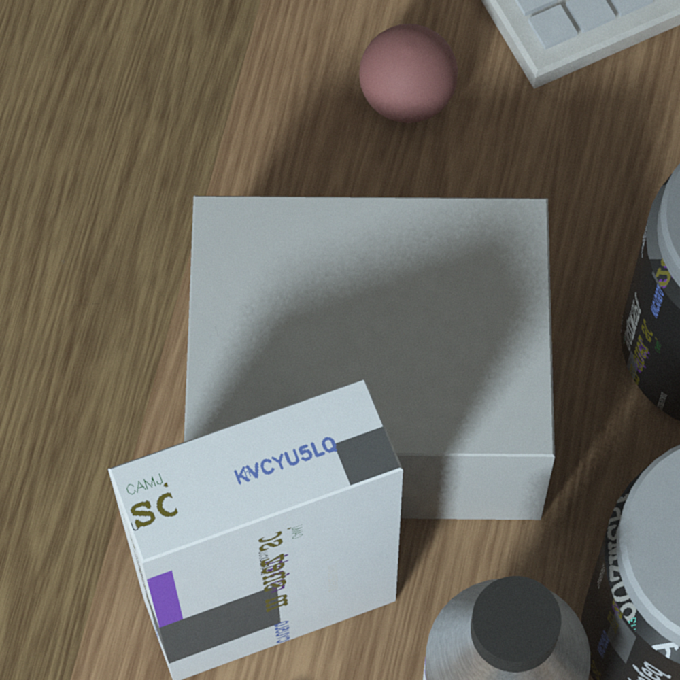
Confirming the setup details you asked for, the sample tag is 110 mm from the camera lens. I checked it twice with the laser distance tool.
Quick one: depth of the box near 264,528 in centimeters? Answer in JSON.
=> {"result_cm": 82}
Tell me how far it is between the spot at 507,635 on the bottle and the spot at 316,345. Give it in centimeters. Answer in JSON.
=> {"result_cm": 17.4}
